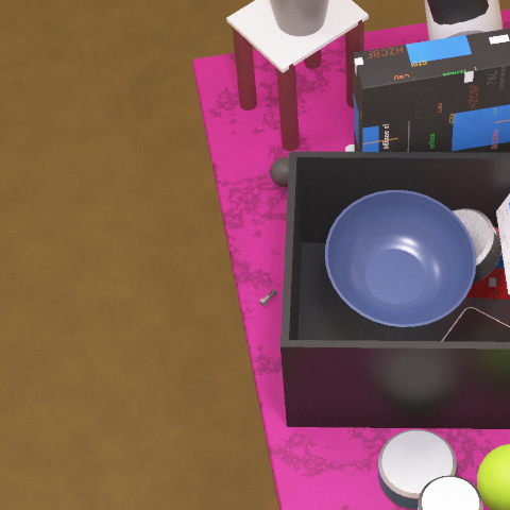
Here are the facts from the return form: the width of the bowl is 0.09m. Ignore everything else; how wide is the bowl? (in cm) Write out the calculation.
True size = 9.0 cm (as stated)
Answer: 9.0 cm
